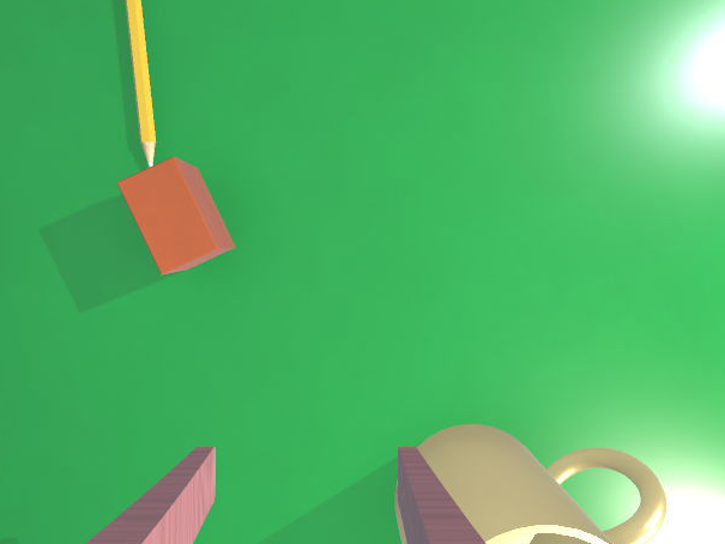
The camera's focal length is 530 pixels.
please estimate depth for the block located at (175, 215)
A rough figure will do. Roughly 10 inches.
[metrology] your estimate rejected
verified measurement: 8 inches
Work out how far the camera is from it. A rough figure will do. 8 inches.
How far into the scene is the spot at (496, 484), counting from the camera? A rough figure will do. Roughly 8 inches.
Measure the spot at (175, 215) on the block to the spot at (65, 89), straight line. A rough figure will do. Roughly 4 inches.
